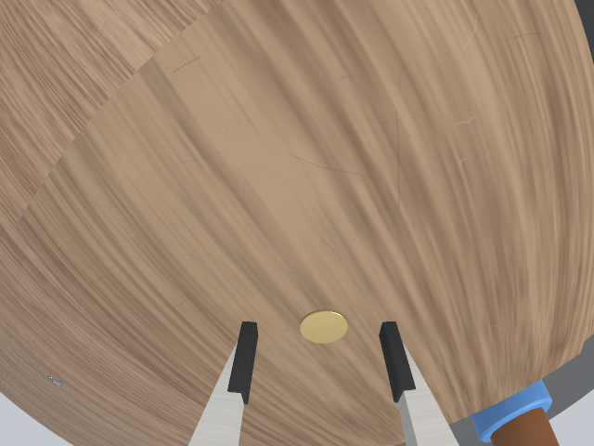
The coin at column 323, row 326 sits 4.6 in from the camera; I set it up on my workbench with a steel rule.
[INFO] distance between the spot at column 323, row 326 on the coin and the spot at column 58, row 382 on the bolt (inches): 9.5
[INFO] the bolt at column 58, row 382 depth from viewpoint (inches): 6.7
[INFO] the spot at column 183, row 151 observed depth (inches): 3.4
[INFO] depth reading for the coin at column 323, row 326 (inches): 4.6
